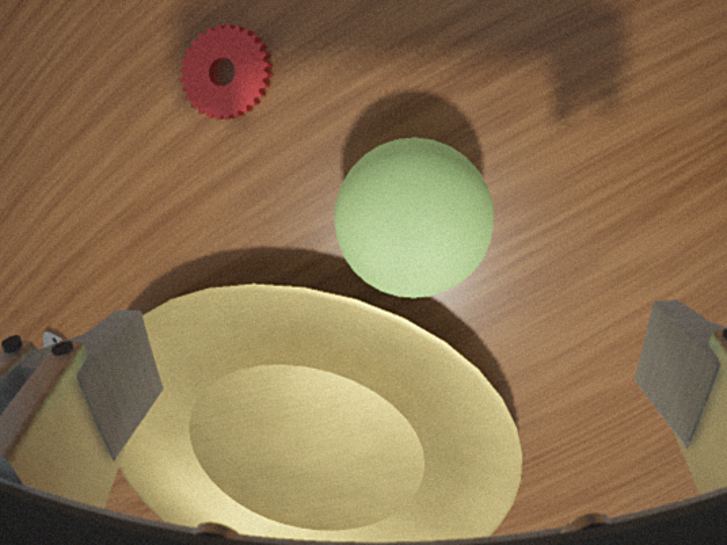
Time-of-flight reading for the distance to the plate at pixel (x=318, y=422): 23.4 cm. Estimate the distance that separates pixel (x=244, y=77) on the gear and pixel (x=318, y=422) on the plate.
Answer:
I get 17.1 cm.
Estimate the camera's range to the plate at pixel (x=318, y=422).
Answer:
That's 23.4 cm.
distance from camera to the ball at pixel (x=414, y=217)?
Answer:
Depth: 13.3 cm.
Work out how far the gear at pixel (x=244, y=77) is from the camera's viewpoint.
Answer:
The camera is 16.6 cm from the gear at pixel (x=244, y=77).
